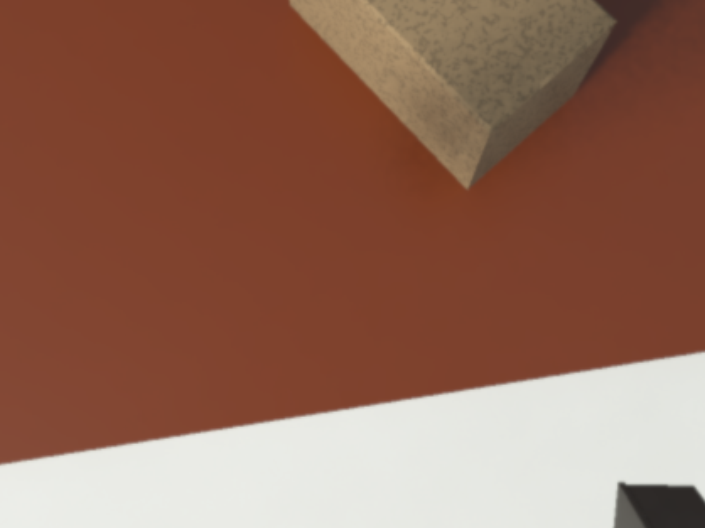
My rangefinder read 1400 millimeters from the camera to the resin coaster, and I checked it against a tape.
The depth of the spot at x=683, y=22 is 247 millimeters.
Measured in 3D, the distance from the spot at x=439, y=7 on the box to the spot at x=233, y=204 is 70 millimeters.
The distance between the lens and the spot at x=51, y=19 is 249 millimeters.
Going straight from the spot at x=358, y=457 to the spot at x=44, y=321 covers 81 millimeters.
